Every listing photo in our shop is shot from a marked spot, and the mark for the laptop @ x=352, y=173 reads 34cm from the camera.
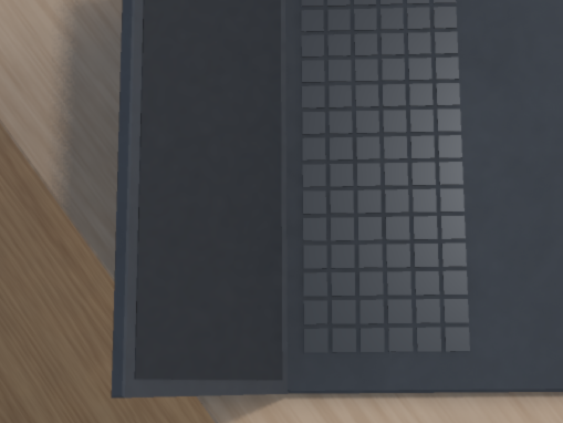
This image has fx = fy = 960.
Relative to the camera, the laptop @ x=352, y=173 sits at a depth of 34cm.
